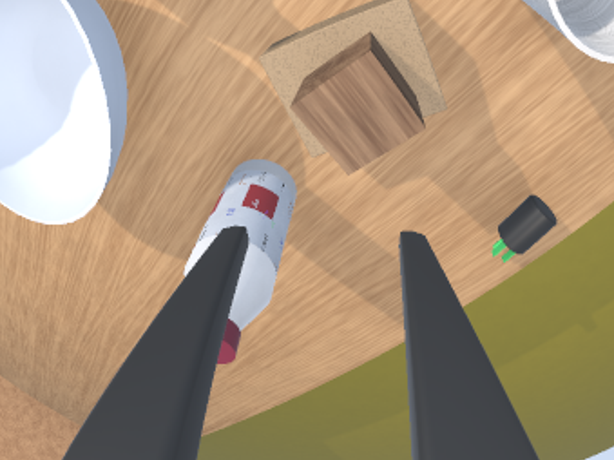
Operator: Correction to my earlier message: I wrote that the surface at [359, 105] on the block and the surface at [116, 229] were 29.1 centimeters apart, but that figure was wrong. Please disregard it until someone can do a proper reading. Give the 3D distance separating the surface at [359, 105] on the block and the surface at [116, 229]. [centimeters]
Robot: 28.3
